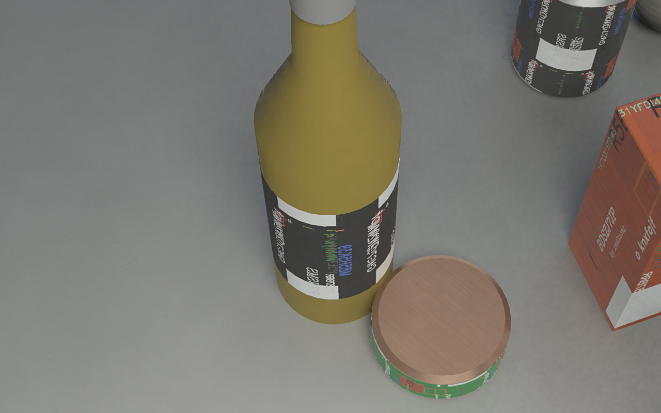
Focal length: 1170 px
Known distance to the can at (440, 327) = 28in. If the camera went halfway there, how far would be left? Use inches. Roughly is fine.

14in

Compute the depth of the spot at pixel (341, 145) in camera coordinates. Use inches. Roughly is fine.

23in

